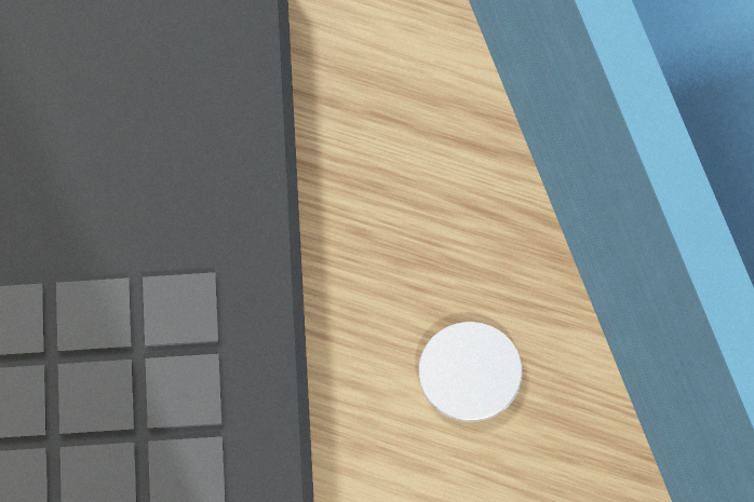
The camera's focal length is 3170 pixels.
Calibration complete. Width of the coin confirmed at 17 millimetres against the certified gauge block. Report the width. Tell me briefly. 17 millimetres wide.
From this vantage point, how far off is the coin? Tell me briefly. Depth: 524 millimetres.
